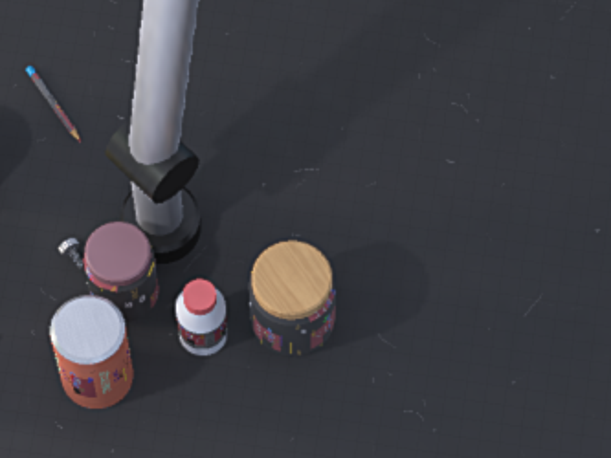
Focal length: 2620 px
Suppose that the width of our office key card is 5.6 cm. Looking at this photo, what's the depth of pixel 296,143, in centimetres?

253

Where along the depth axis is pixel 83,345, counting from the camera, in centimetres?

231

